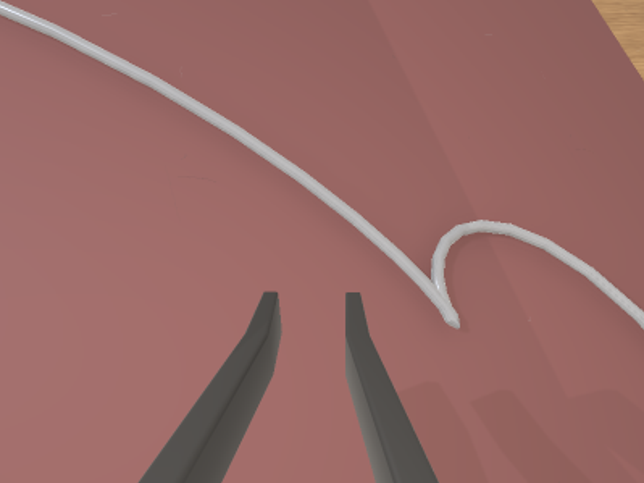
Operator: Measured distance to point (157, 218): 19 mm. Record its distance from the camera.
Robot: 19 mm can't be right. It looks like about 18.6 cm.
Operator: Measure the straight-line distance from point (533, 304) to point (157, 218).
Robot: roughly 19.5 cm
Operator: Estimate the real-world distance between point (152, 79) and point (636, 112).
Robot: roughly 34.8 cm
